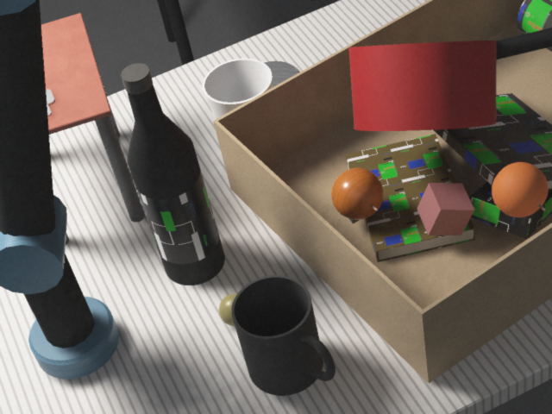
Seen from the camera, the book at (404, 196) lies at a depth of 1332 mm.
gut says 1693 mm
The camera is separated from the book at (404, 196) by 1332 mm.
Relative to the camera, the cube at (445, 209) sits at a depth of 1237 mm.
